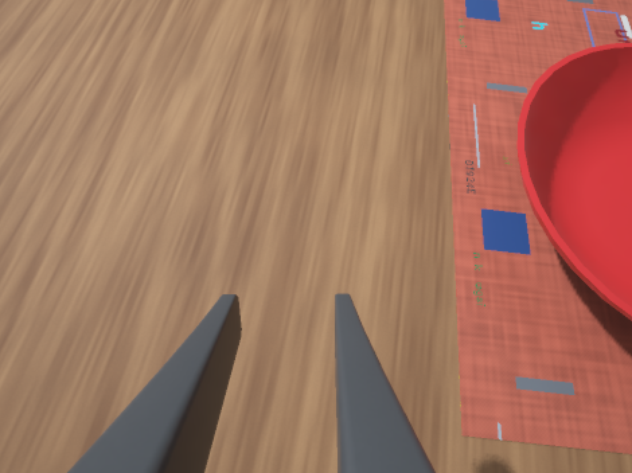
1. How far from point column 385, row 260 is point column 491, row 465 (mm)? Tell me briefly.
Just about 86 mm.
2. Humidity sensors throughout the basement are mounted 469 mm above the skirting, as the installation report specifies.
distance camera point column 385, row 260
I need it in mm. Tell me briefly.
Maybe 184 mm.
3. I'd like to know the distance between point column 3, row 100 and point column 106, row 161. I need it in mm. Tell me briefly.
My estimate is 68 mm.
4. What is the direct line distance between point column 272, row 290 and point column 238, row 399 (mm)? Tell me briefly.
They're about 43 mm apart.
